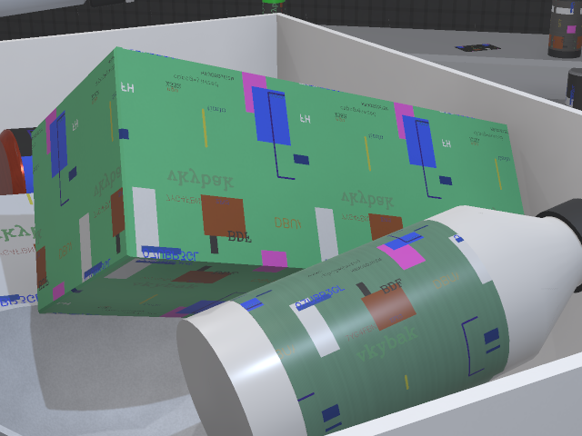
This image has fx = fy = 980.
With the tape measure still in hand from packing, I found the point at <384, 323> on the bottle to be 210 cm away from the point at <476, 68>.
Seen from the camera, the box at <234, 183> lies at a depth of 32.4 cm.
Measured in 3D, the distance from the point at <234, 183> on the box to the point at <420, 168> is 8.8 cm.
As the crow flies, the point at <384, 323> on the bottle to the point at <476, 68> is 210 cm.
